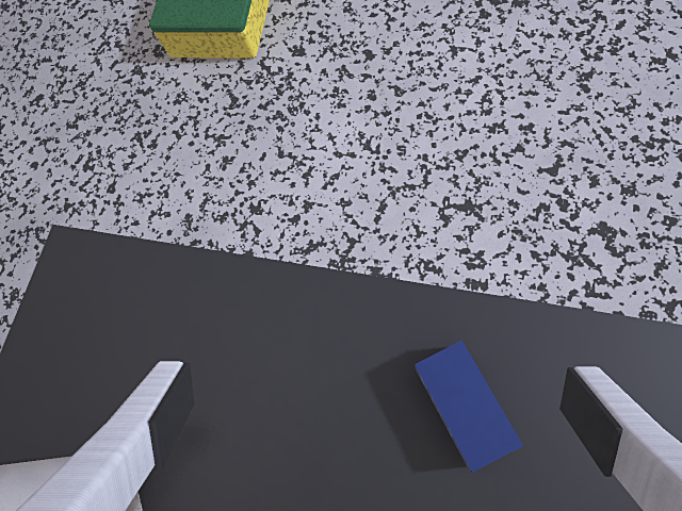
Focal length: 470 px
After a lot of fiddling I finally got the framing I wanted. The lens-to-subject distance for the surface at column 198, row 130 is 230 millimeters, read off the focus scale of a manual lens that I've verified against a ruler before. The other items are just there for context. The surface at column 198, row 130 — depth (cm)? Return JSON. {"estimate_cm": 23}
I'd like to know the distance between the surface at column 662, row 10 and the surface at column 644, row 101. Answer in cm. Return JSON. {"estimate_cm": 5}
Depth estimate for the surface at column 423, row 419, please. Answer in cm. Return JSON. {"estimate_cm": 17.2}
